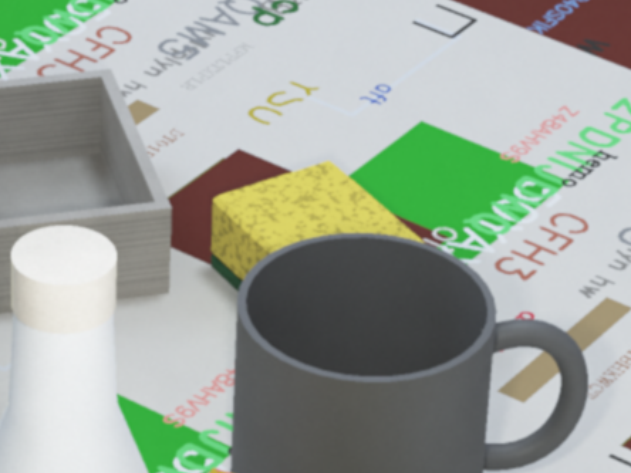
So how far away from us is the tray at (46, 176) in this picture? 1.56 meters
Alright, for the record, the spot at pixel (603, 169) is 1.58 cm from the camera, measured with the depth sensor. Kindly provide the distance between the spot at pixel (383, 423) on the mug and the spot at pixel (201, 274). 0.21 meters
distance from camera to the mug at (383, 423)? 1.31 meters
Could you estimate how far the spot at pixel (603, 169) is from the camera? About 1.58 meters, going by the photo. Is 1.58 cm a typo?
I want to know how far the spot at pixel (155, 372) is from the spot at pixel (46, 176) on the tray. 0.13 meters
